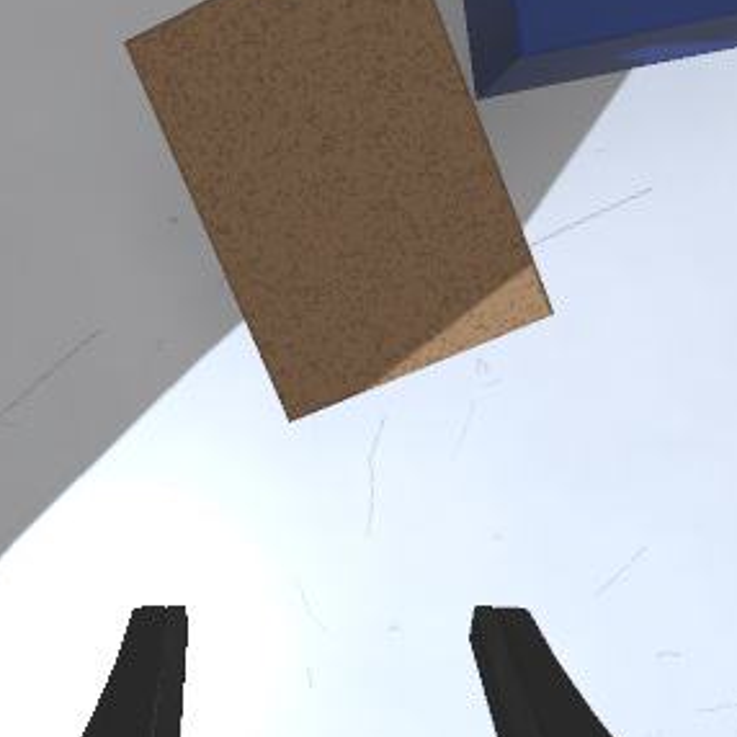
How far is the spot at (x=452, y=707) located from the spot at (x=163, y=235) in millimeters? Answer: 154mm
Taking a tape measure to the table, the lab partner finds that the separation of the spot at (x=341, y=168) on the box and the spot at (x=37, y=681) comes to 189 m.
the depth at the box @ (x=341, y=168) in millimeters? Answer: 168mm
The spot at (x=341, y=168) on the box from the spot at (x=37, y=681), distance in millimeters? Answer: Roughly 189mm. The 189 m figure must have the wrong number or unit.
